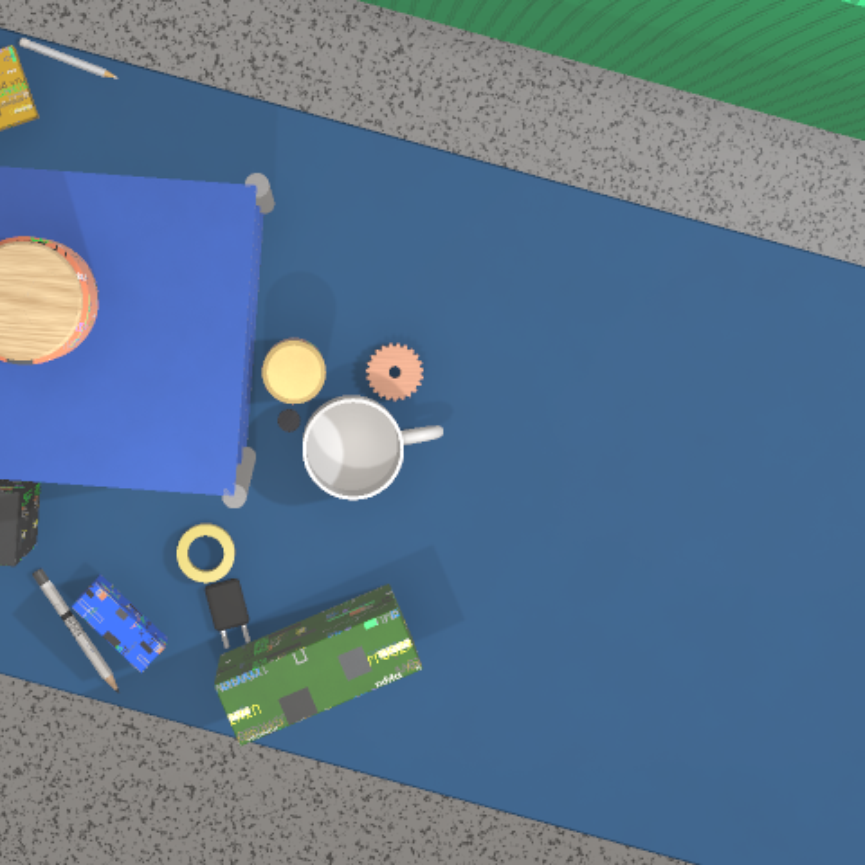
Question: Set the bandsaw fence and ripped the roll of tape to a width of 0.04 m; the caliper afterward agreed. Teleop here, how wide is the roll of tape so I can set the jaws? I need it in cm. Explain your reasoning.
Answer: True size = 4.0 cm, as given
Answer: 4.0 cm
